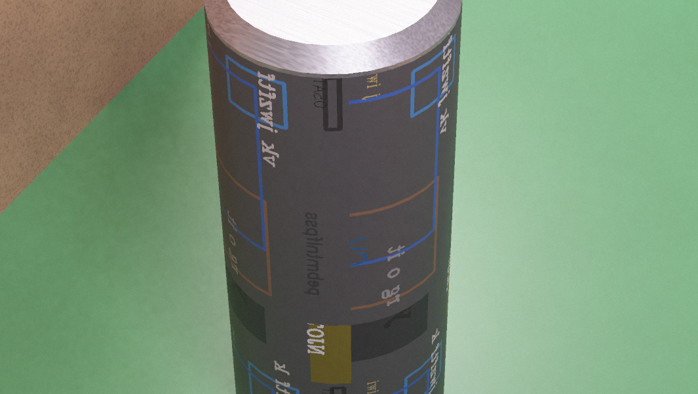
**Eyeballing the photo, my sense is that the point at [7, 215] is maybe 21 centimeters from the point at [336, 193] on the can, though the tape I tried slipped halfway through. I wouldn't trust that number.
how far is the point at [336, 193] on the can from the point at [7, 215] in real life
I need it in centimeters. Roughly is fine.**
17 centimeters

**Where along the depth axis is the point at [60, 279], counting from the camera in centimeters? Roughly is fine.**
47 centimeters

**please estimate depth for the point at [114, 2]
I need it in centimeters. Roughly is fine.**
51 centimeters

